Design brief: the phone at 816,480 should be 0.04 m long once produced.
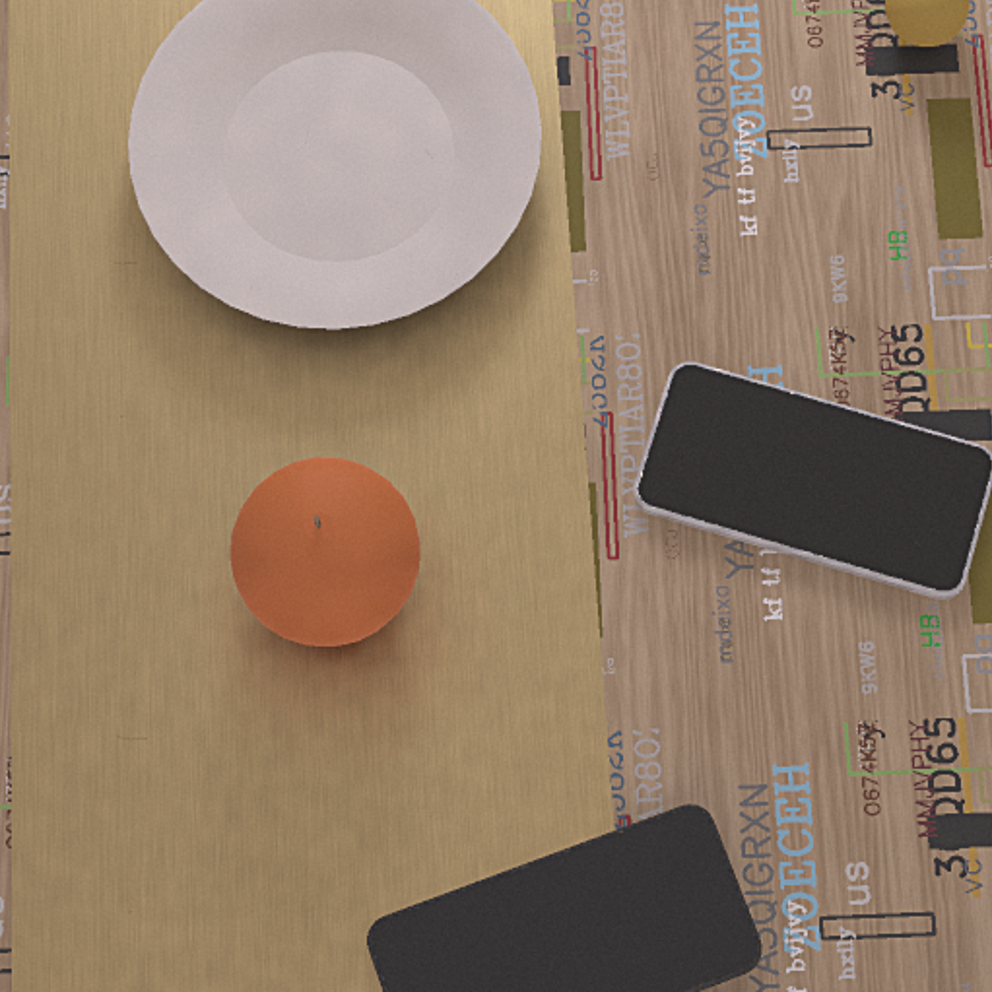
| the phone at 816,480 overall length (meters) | 0.15 |
